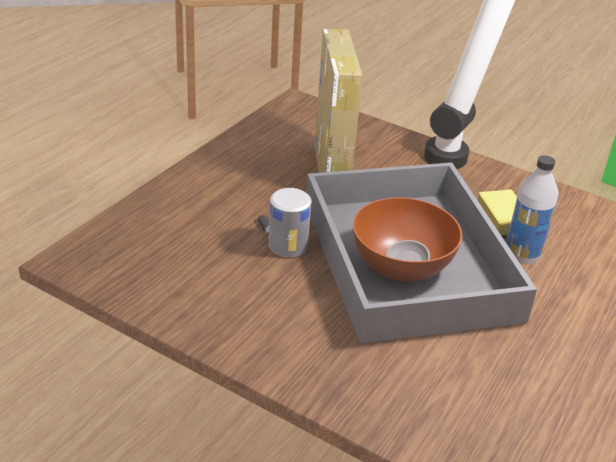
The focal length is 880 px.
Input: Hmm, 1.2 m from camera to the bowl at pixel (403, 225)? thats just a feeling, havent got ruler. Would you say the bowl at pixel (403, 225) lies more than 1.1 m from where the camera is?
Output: yep
